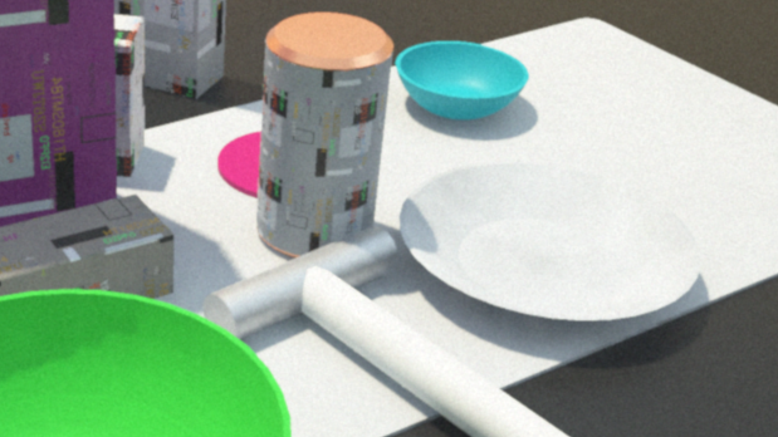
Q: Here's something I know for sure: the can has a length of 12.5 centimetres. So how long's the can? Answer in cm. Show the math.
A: True size ≈ 12.5 cm, as given
There's nothing to calculate: the length is 12.5 cm.
